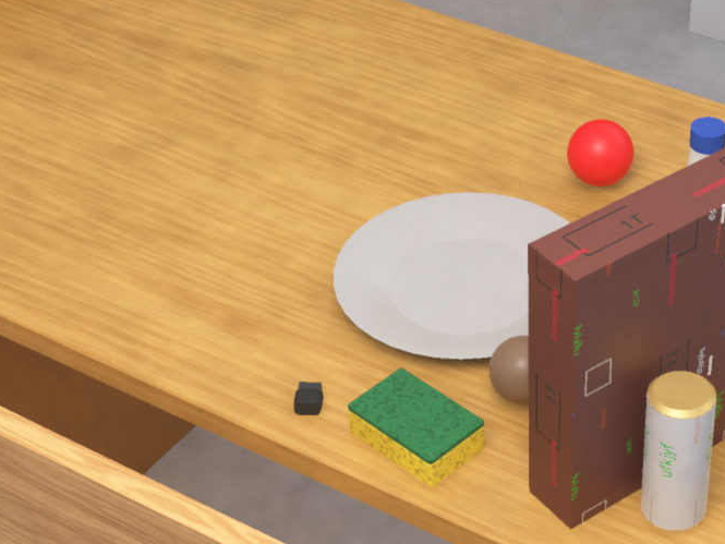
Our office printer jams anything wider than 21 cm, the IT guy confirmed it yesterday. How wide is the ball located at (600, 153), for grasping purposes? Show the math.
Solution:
Depth ≈ 176.7 cm
Endpoints: (567, 152), (632, 152)
Size in pixels = 632 - 567 = 65 px
Focal length ≈ 1800 px
Real size = depth × size in pixels / focal length = 176.7 × 65 / 1800 = 6.4 cm
